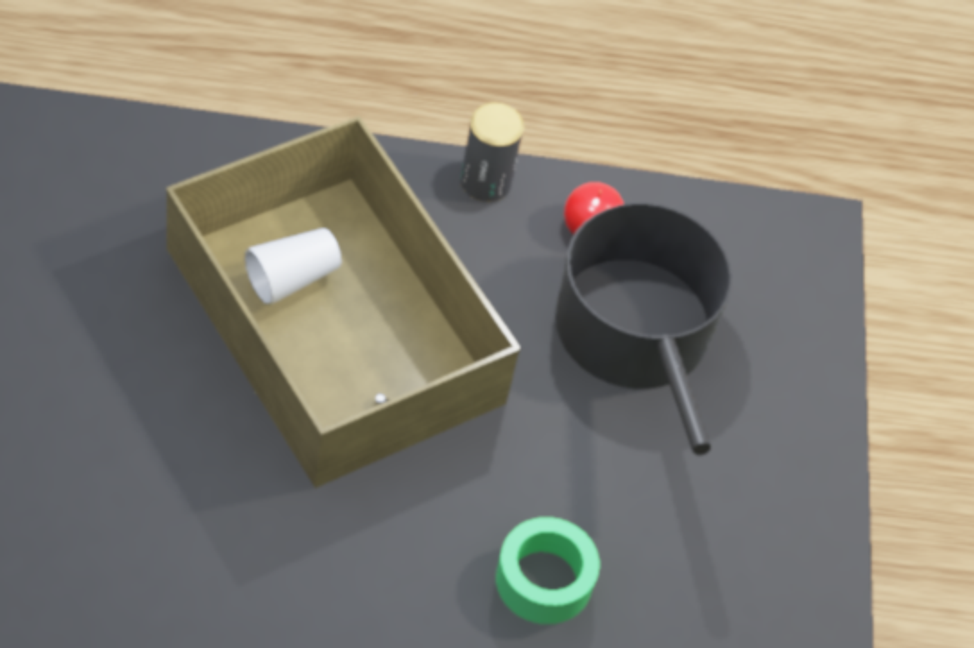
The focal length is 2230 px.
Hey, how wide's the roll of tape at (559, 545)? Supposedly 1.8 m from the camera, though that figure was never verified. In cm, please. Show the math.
Depth ≈ 250.0 cm
Edges: (502, 556), (592, 586)
Apparent size = √((592 - 502)² + (586 - 556)²) = 95 px
True size = depth × apparent size / focal length = 250.0 × 95 / 2230 = 10.7 cm
